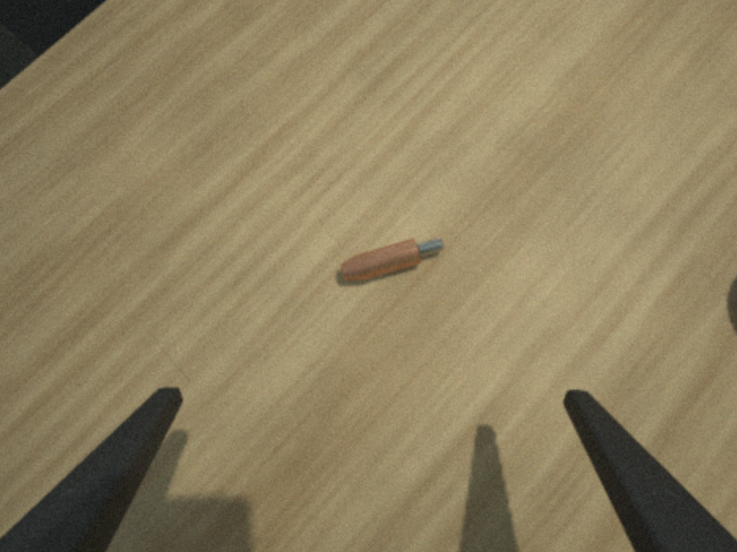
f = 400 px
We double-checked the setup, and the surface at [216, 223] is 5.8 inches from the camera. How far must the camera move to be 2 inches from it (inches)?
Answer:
3.8 inches
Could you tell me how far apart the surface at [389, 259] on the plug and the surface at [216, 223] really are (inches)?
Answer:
Around 2.6 inches
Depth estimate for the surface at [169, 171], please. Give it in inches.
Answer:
Around 6.1 inches
